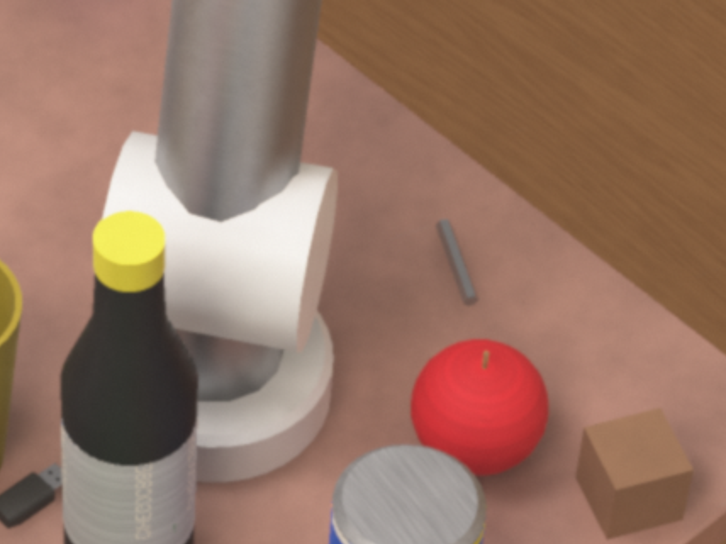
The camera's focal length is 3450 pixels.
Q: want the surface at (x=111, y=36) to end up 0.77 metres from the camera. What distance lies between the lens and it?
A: Roughly 1.82 metres.
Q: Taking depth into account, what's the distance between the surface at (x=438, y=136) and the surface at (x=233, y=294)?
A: Roughly 0.27 metres.
